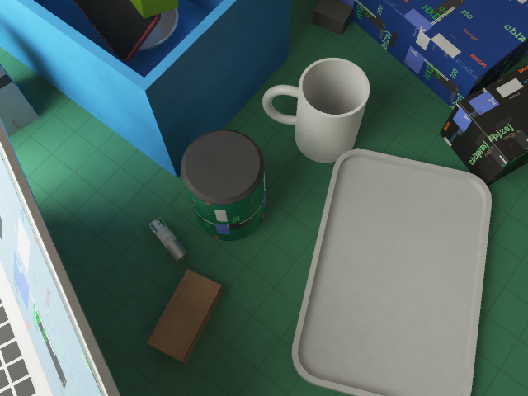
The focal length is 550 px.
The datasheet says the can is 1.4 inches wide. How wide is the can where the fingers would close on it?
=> 1.4 inches
